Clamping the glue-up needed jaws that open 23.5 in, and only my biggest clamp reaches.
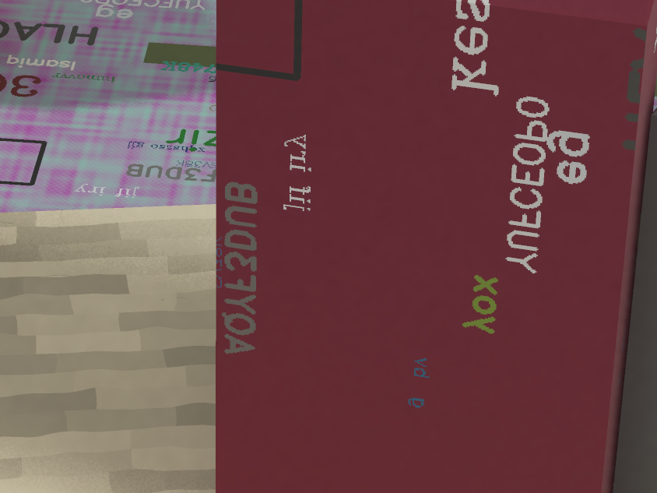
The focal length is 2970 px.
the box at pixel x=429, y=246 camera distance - 25.7 in
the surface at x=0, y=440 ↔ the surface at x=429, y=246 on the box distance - 6.1 in
